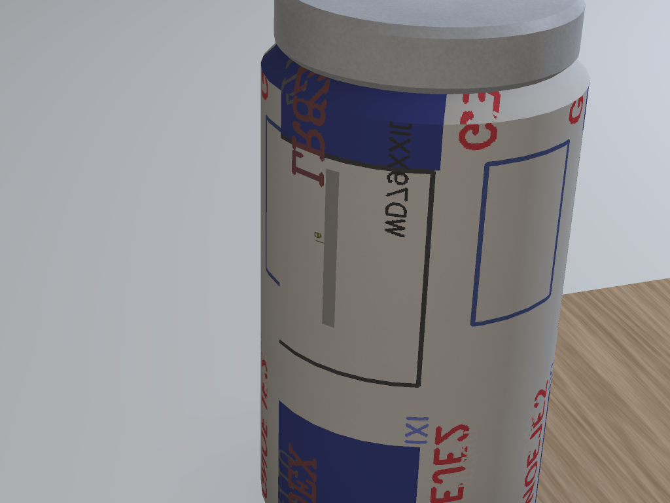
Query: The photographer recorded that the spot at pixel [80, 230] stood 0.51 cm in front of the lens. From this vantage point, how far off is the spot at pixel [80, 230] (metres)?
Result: That 0.51 cm doesn't fit this picture. I'd estimate 0.51 meters.
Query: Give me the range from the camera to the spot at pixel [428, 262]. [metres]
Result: 0.276 meters
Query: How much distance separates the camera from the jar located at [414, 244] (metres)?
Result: 0.274 meters
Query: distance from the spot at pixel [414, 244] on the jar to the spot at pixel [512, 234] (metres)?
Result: 0.023 meters
